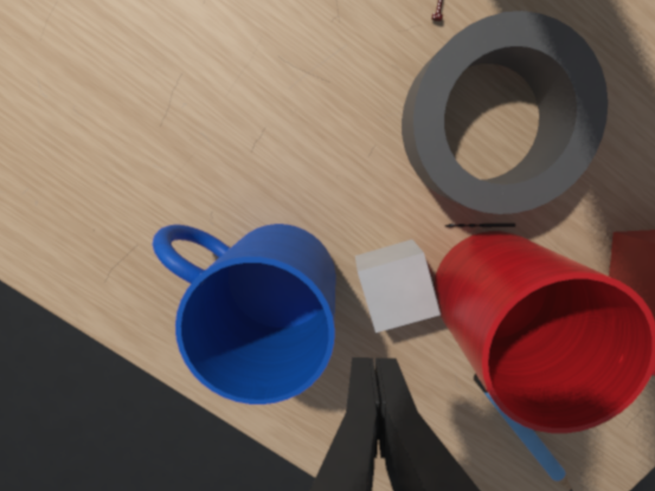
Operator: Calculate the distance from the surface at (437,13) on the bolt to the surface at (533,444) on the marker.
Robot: 0.32 meters
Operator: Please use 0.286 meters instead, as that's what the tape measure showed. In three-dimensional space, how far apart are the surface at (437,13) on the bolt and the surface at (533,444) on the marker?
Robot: 0.286 meters
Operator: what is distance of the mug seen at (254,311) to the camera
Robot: 0.286 meters
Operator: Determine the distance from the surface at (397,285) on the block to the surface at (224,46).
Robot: 0.172 meters
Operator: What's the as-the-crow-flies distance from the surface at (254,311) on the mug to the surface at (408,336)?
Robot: 0.105 meters
